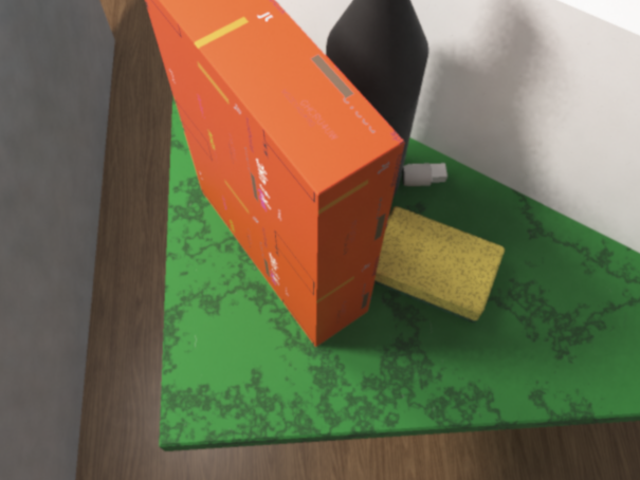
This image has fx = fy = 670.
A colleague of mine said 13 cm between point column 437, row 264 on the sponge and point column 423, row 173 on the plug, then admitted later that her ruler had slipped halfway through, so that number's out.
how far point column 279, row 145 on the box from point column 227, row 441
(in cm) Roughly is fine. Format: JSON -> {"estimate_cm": 30}
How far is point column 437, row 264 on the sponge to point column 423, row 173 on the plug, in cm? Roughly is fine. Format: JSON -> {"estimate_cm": 10}
